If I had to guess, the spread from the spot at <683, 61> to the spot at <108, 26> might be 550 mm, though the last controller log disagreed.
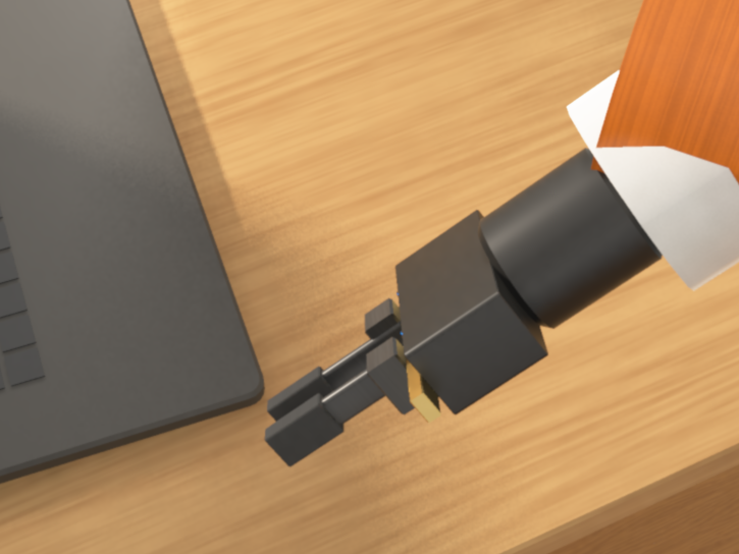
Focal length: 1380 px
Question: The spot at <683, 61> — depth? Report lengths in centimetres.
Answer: ~45.5 cm.

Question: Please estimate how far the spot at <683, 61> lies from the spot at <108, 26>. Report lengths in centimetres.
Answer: ~39.8 cm.

